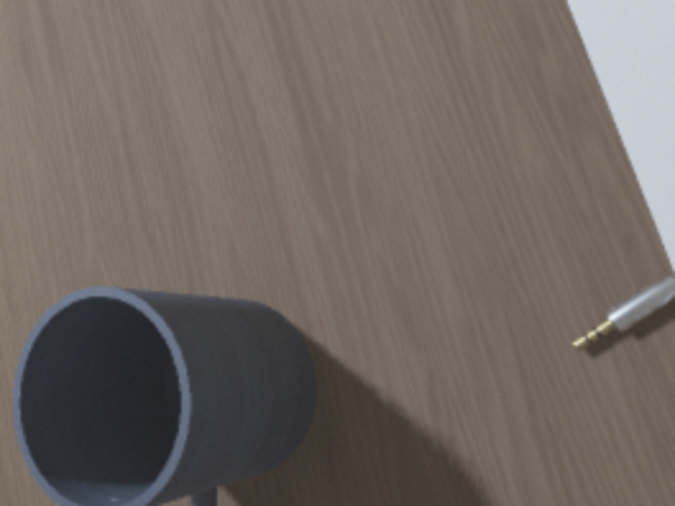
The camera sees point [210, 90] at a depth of 33 centimetres.
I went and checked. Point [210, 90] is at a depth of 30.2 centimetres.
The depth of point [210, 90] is 30.2 centimetres.
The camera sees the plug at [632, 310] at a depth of 23.4 centimetres.
